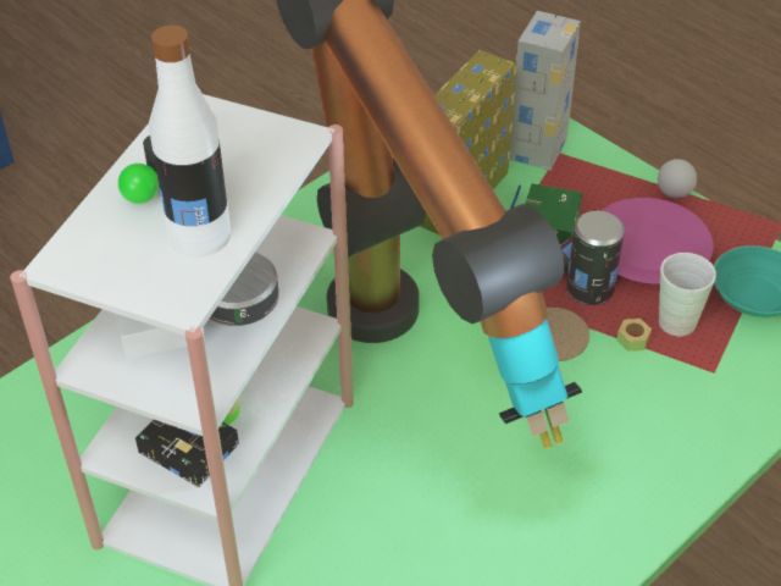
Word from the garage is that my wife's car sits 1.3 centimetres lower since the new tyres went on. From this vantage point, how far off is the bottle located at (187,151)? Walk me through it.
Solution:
Actual span ≈ 5.8 cm
Edge pixels: (152, 145), (218, 137)
Span in pixels = √((218 − 152)² + (145 − 137)²) = 66 px
Focal length ≈ 1350 px
Distance from the camera = focal length × actual span / span in pixels = 1350 × 5.8 / 66 = 118.6 cm
